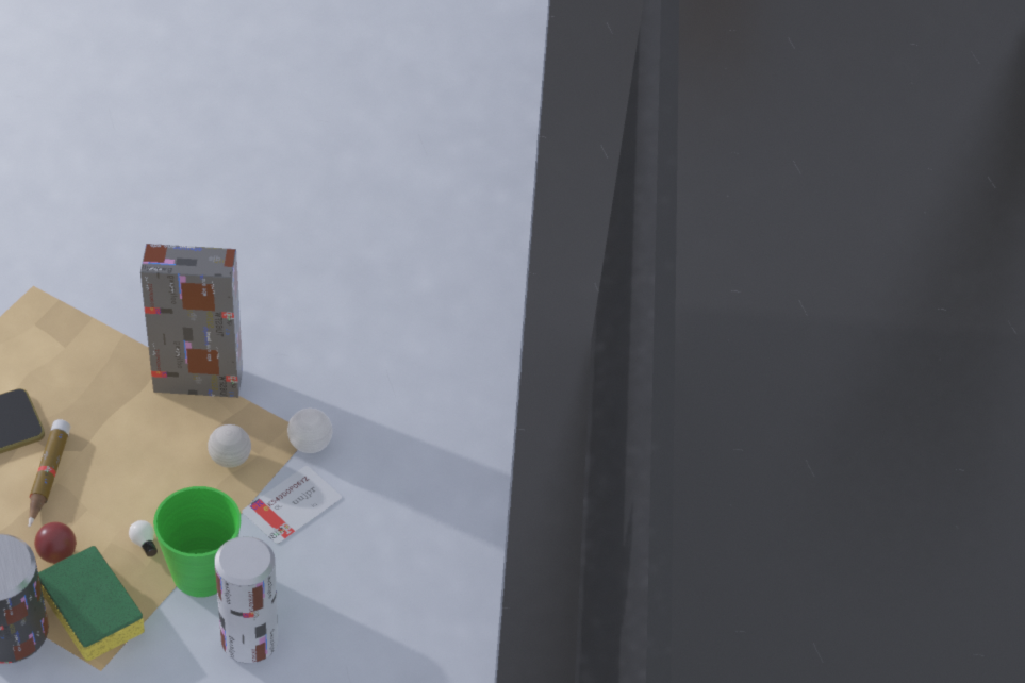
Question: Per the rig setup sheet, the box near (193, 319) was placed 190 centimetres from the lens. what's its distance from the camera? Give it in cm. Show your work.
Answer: Depth: about 190.0 cm (from the question)
No estimate is needed, so the answer is 190.0 cm.
